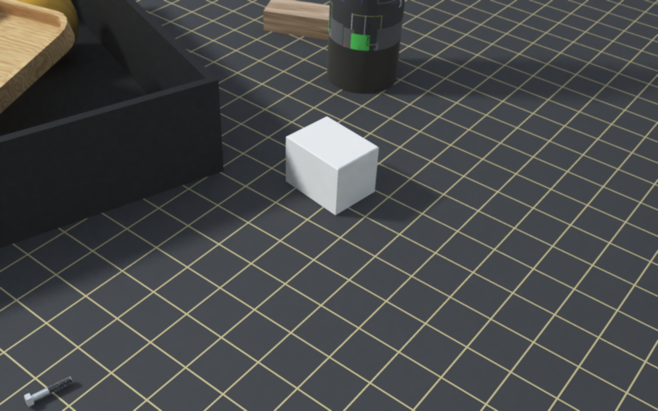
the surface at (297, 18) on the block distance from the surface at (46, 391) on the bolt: 42.8 cm.
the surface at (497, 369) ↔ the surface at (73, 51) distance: 46.1 cm.
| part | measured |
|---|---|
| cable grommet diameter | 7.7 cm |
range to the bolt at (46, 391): 40.9 cm.
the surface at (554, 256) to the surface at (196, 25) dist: 40.6 cm.
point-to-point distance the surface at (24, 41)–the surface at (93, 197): 14.7 cm.
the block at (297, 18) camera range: 72.3 cm.
